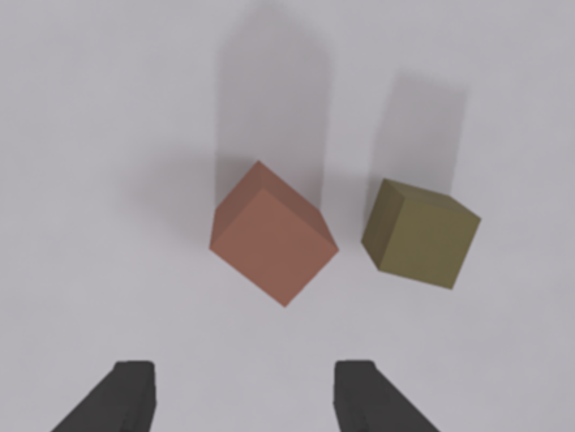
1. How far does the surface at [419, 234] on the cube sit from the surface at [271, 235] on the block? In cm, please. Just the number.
5.5
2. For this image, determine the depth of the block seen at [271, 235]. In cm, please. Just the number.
16.9
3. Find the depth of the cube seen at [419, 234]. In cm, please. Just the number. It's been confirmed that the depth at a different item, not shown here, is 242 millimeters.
18.8
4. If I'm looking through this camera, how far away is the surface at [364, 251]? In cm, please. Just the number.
22
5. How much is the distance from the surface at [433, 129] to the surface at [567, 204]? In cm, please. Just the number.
6.5
